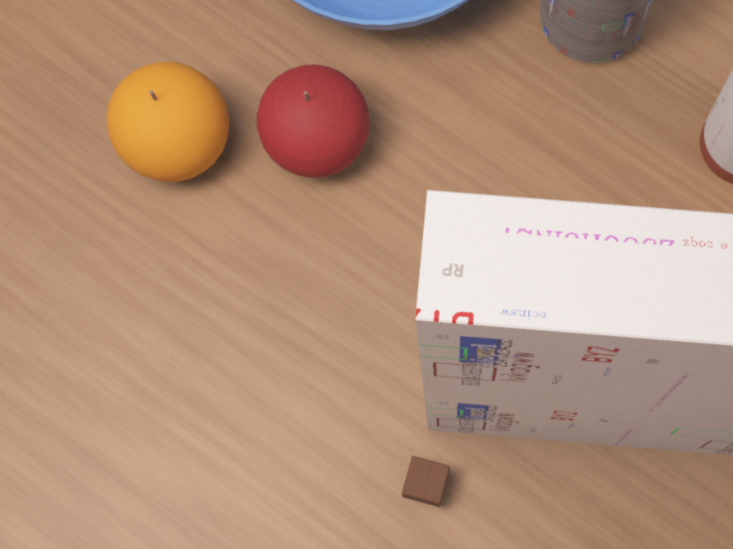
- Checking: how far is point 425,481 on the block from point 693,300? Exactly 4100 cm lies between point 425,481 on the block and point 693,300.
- It looks closer to 29 cm, so I'd double-check that 4100 cm.
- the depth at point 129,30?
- 82 cm
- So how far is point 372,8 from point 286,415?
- 28 cm
